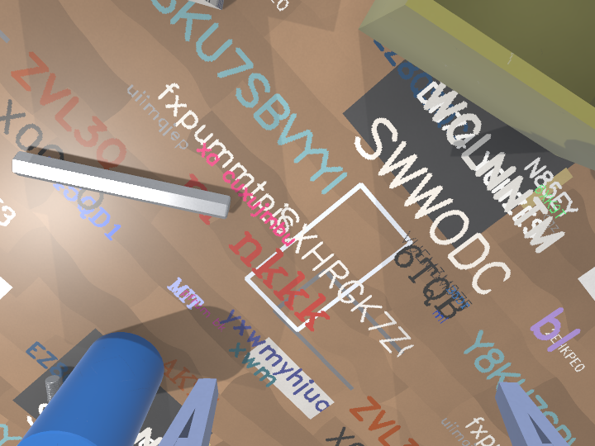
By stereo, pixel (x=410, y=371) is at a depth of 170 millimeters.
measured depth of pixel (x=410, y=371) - 170 millimeters.
